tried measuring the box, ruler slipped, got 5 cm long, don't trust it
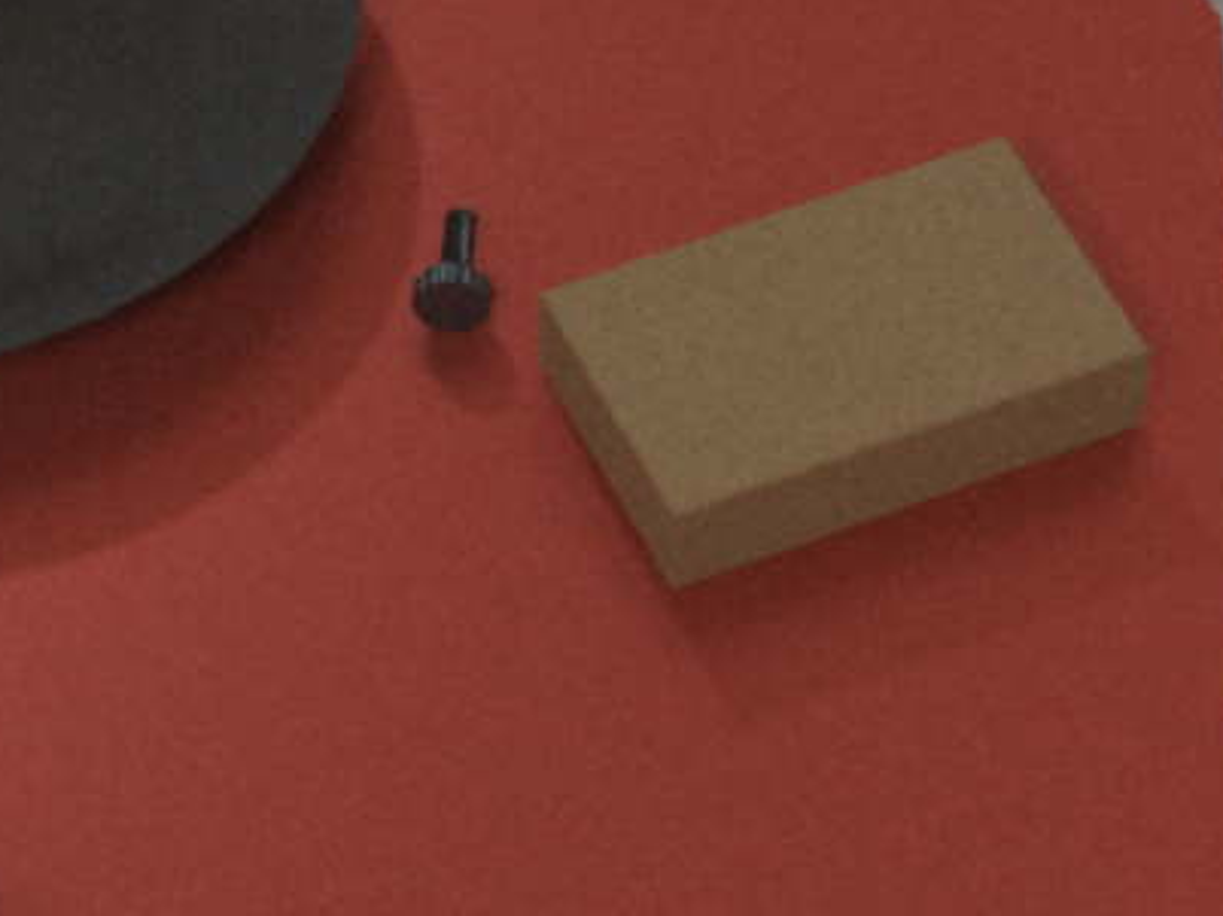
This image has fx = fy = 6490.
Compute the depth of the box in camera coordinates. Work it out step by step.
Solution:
Actual size ≈ 9.4 cm
Endpoints: (590, 446), (1092, 269)
Size in pixels = √((1092 − 590)² + (446 − 269)²) = 532 px
Depth = focal length × actual size ÷ size in pixels = 6490 × 9.4 ÷ 532 = 114.7 cm
